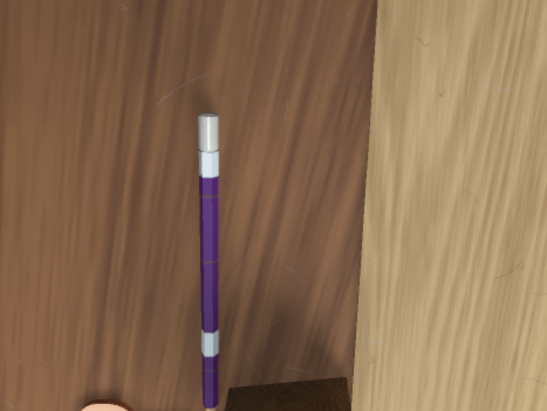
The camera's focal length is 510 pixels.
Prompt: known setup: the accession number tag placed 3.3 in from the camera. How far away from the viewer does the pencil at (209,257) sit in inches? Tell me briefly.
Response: Depth: 8.1 in.

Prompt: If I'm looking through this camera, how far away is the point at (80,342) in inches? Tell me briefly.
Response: The point at (80,342) sits about 9 in away.

